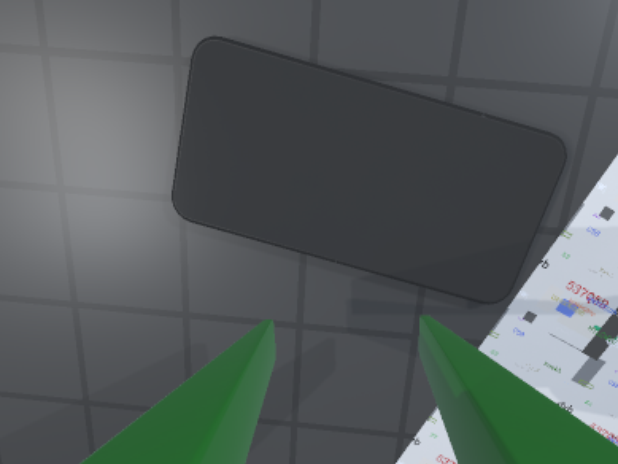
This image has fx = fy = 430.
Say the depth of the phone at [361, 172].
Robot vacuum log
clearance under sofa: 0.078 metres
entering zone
It's roughly 0.171 metres from the lens.
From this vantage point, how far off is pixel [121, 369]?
0.21 metres, roughly.
